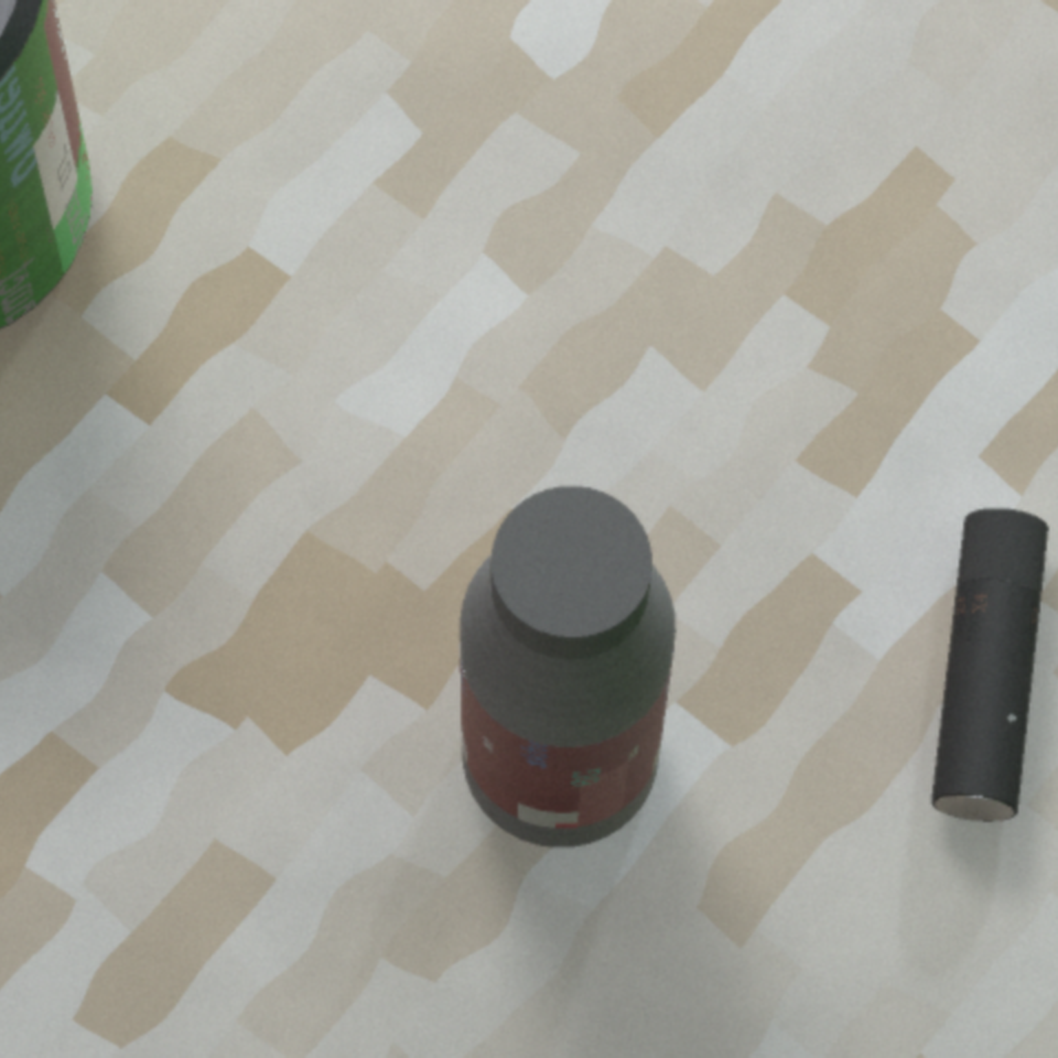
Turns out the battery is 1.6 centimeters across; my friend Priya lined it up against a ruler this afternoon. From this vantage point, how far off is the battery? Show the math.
Physical size = 1.6 cm (your figure)
Opposite edges: (949, 659), (1032, 669)
Size in pixels = √((1032 − 949)² + (669 − 659)²) = 84 px
Focal length ≈ 3960 px
Distance from the camera = focal length × physical size / size in pixels = 3960 × 1.6 / 84 = 75.4 cm
